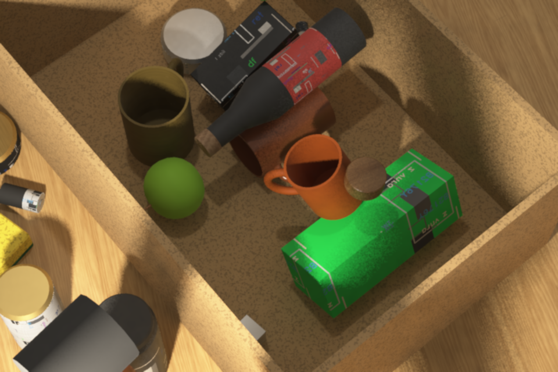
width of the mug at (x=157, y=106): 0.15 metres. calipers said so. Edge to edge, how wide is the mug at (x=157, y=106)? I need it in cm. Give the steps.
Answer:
Actual span ~ 15.0 cm, as given
Answer: 15.0 cm
